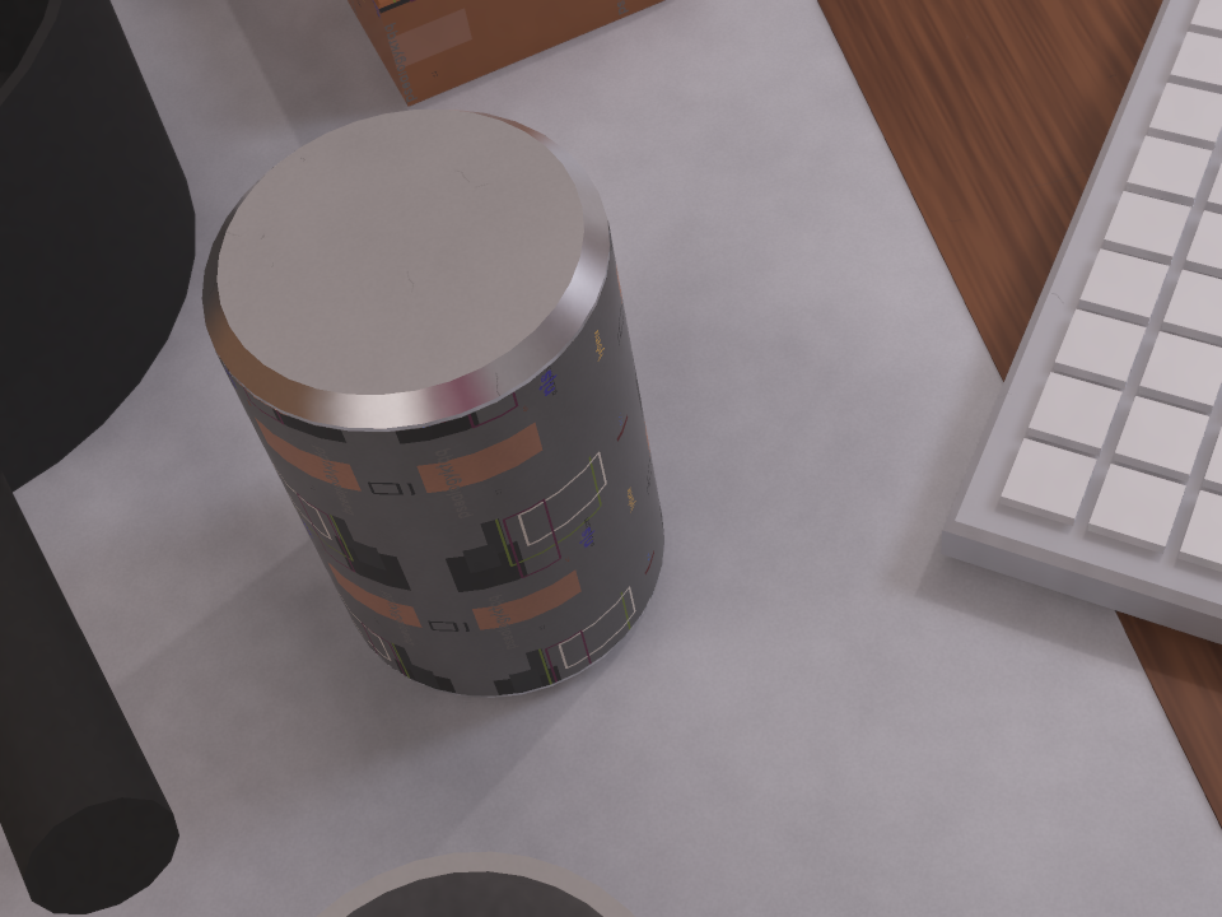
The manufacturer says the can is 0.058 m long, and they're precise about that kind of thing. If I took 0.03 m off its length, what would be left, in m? 0.028 m
